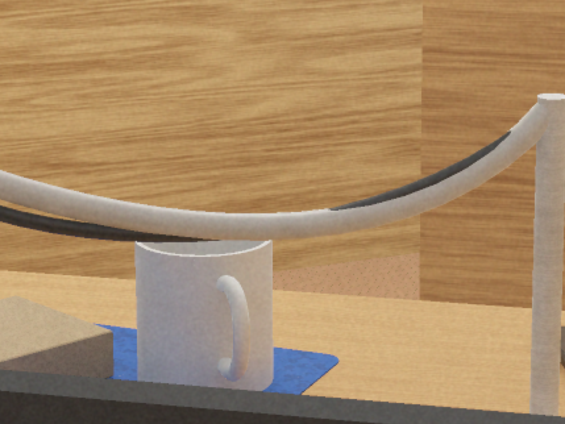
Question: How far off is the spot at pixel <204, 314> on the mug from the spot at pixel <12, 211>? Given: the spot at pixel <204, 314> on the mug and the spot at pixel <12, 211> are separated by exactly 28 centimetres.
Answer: 28 centimetres

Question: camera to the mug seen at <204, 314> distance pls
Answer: 128.5 centimetres

